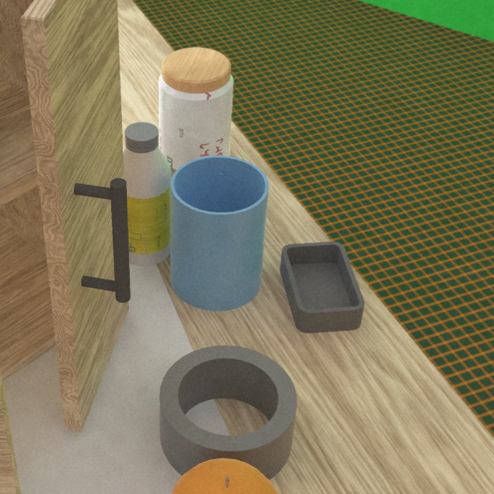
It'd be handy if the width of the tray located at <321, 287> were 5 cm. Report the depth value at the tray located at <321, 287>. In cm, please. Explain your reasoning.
Actual span ≈ 6.3 cm
Opposite edges: (287, 296), (355, 277)
Span in the image = sqrt((355 - 287)^2 + (296 - 277)^2) = 71 px
Focal length ≈ 970 px
Distance = focal length * actual span / span in the image = 970 * 6.3 / 71 = 86.1 cm
